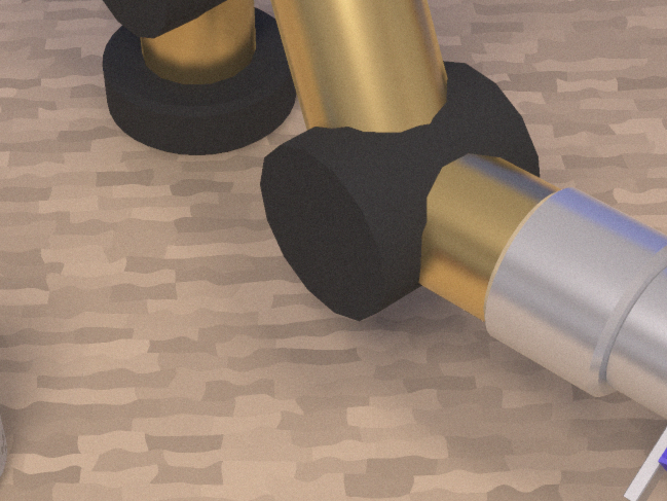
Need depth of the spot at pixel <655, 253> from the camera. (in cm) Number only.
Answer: 59.2
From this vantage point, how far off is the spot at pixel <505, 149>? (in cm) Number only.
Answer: 65
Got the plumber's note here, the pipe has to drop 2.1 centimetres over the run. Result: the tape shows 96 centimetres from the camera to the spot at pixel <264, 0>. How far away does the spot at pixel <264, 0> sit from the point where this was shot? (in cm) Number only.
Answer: 96
